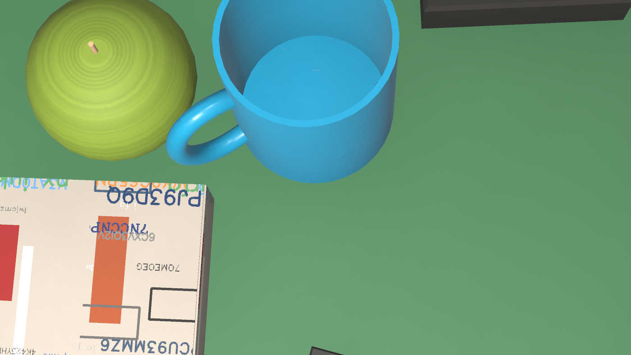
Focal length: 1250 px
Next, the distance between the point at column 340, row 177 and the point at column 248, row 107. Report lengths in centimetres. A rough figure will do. about 11 centimeters
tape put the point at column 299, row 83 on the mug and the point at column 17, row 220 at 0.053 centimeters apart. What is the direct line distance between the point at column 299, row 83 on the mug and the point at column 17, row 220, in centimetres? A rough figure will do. It looks closer to 16 centimeters, so I'd double-check that 0.053 centimeters.
